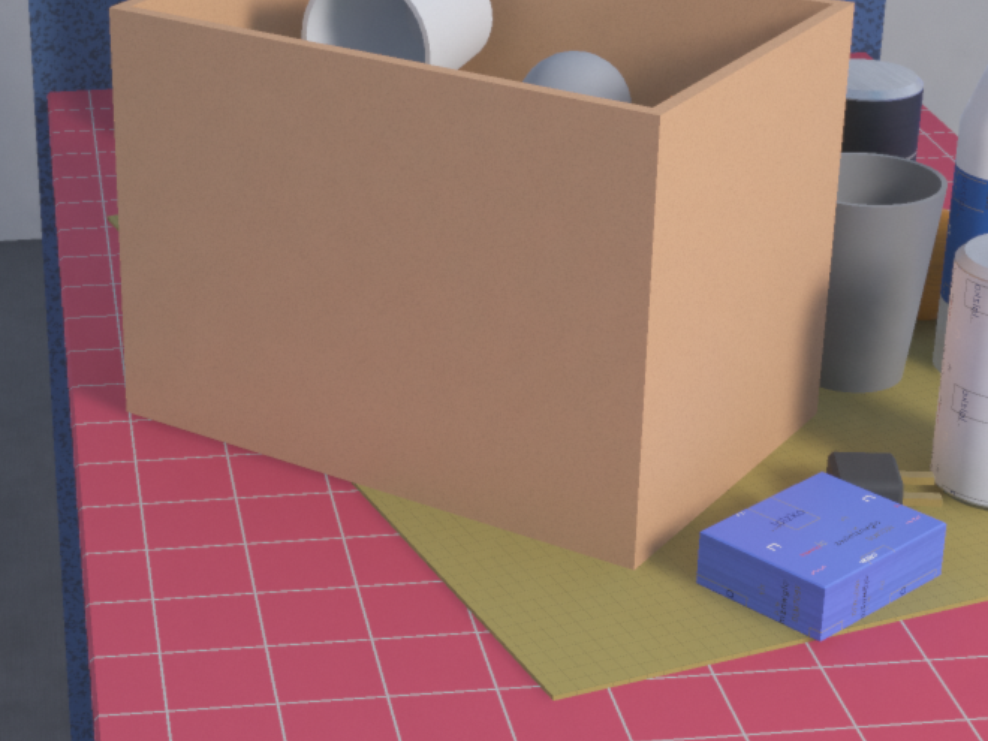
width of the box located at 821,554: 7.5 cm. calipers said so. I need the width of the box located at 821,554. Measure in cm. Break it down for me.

Real span ≈ 7.5 cm (your figure)
No estimate is needed, so the answer is 7.5 cm.
